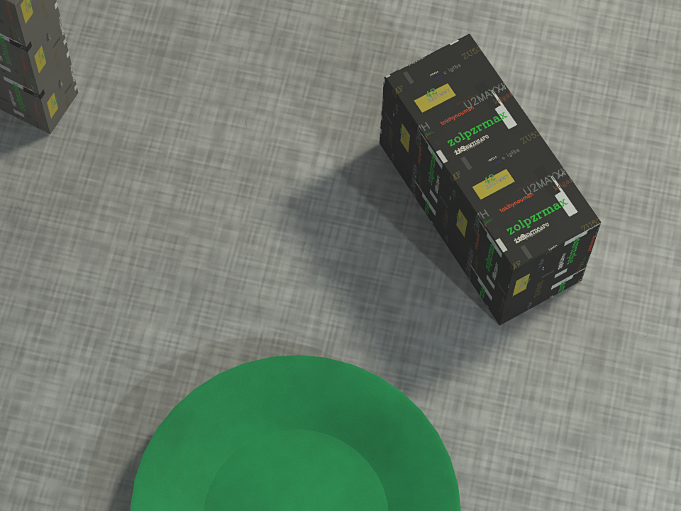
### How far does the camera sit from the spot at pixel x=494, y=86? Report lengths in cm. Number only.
121.6

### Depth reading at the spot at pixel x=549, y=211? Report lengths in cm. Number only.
118.1

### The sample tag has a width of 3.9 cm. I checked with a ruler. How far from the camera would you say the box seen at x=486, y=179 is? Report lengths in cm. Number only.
118.9

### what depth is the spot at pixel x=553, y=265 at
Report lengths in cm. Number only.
120.2

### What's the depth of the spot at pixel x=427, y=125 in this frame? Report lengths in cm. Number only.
120.4

